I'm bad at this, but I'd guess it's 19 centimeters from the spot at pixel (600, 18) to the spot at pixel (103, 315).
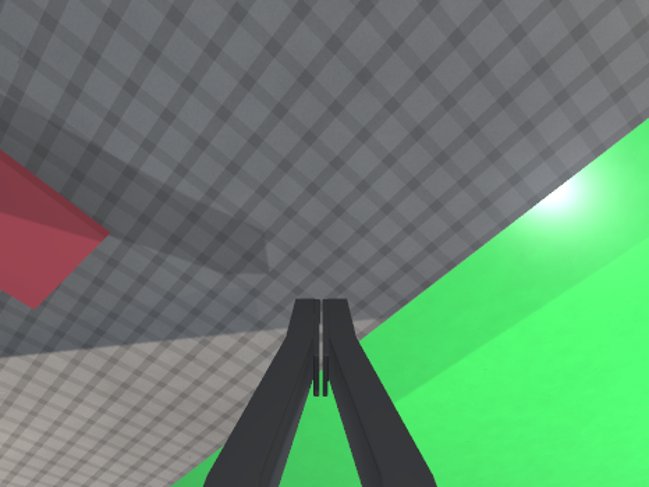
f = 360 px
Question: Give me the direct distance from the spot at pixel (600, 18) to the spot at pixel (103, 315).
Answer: My estimate is 22.5 centimeters.

